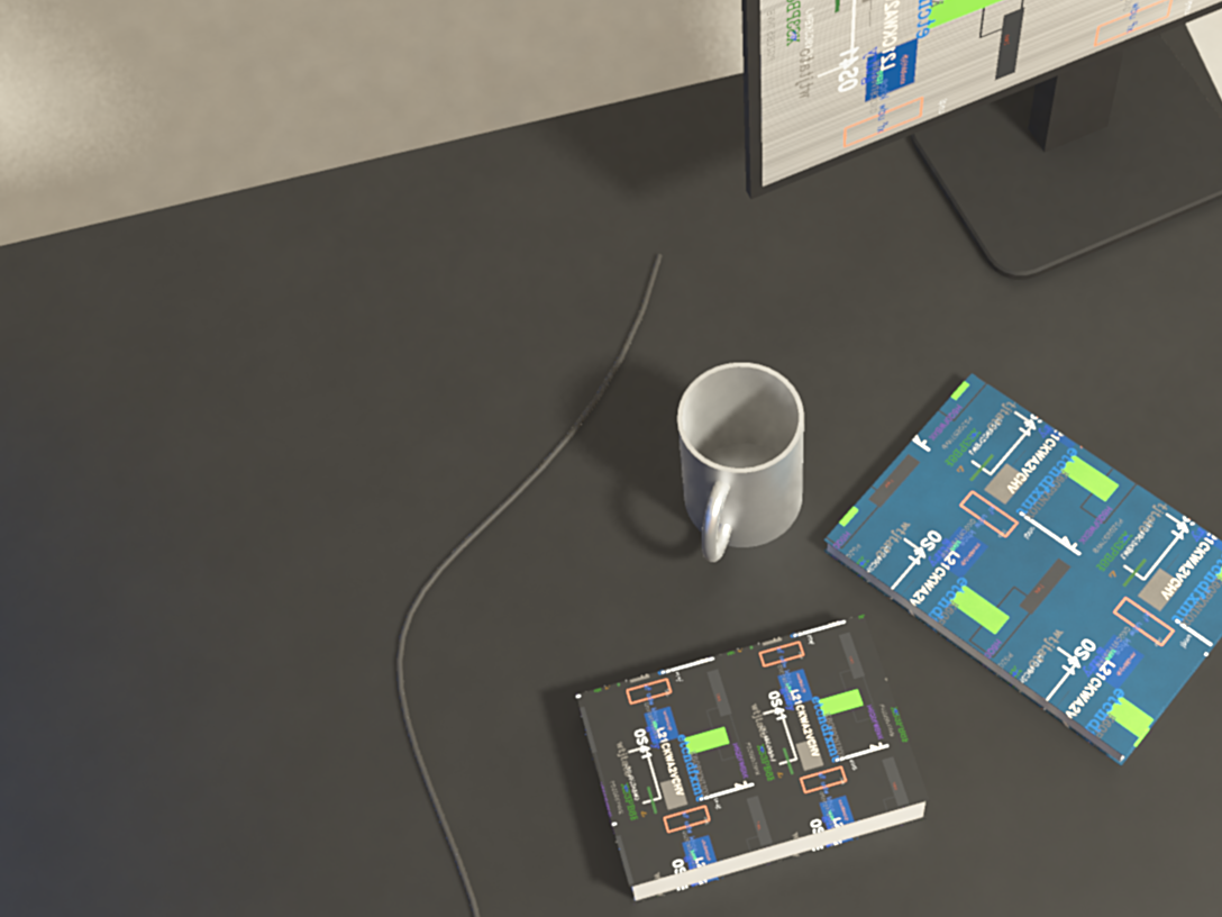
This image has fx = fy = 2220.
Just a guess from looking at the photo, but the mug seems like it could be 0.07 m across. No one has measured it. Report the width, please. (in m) About 0.08 m.
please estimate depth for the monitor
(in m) 1.5 m, roughly.
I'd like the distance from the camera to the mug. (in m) Its depth is about 1.56 m.
